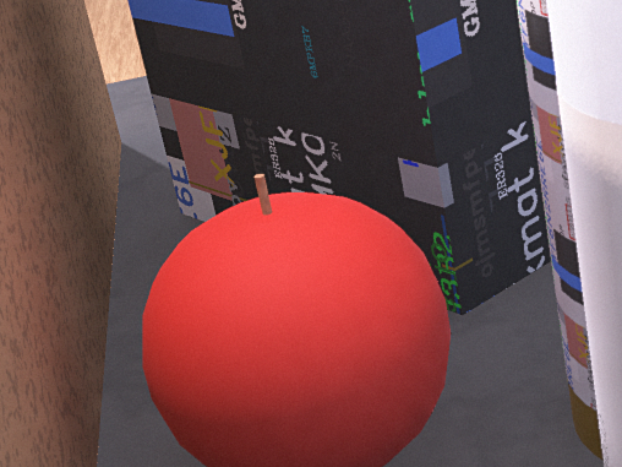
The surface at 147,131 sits 65.7 centimetres from the camera.
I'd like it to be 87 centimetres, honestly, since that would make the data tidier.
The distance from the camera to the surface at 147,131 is 65.7 centimetres.
